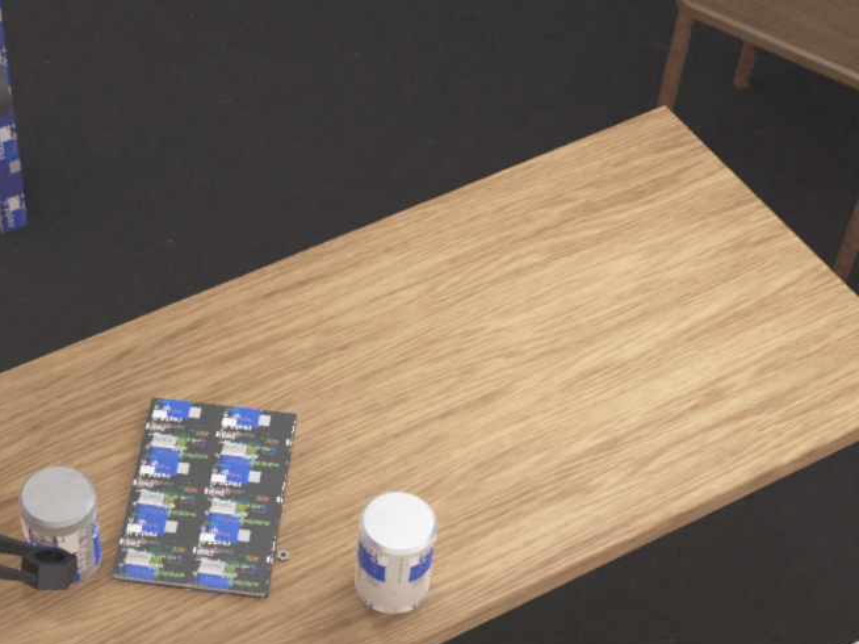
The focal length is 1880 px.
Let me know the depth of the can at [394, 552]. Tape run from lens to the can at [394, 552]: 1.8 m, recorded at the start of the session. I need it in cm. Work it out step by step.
Depth: about 180.0 cm (given)
No estimate is needed, so the answer is 180.0 cm.
